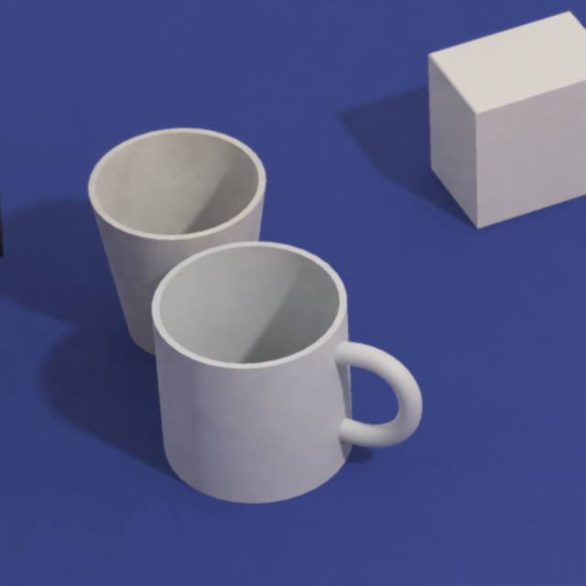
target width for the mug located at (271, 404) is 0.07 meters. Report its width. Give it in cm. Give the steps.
Distance ≈ 161.5 cm
Edge pixels: (162, 420), (347, 322)
Apparent size = √((347 - 162)² + (420 - 322)²) = 209 px
Focal length ≈ 3780 px
Actual size = distance × apparent size / focal length = 161.5 × 209 / 3780 = 8.9 cm
